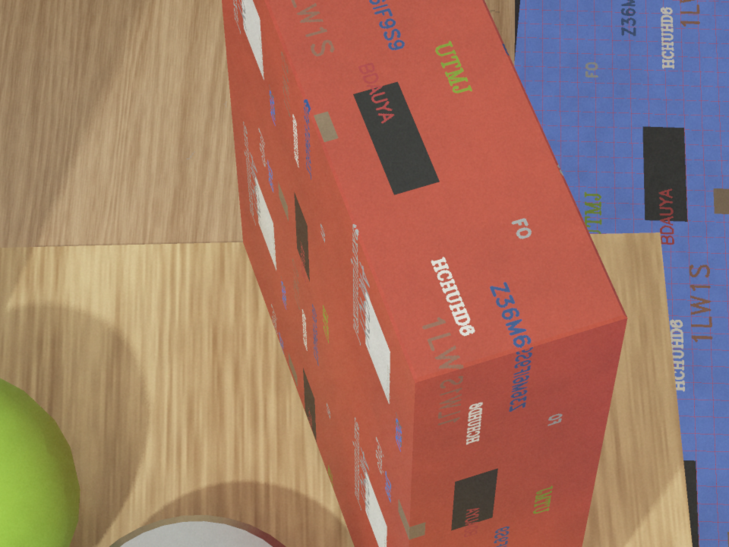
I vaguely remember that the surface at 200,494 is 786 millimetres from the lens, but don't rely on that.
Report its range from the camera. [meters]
0.81 m.

